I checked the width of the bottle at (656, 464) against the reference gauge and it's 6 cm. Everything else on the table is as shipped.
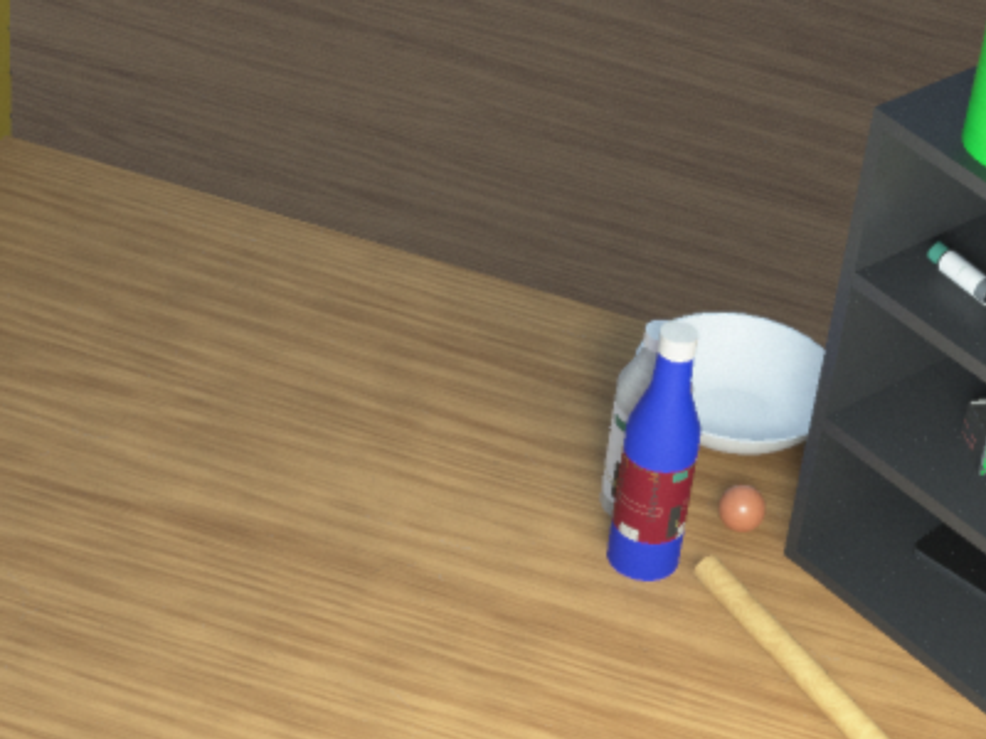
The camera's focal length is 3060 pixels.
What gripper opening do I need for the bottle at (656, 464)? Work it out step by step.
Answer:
True span ~ 6.0 cm (as stated)
Answer: 6.0 cm
